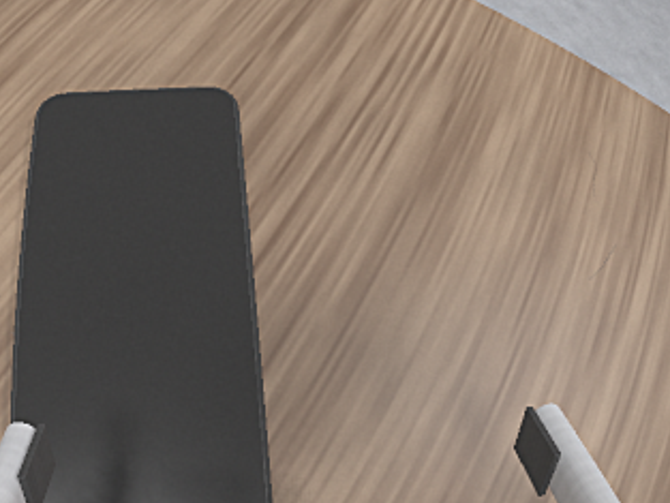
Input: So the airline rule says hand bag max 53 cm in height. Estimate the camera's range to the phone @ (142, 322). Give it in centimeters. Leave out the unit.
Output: 17.9
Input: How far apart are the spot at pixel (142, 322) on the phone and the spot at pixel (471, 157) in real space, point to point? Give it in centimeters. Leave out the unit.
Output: 14.1
